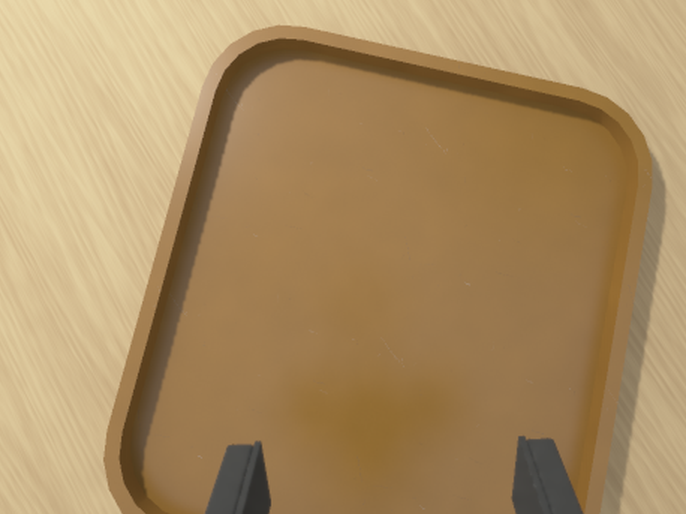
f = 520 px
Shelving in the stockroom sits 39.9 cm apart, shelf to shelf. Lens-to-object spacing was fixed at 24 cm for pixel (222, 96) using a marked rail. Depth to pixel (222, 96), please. 24 cm
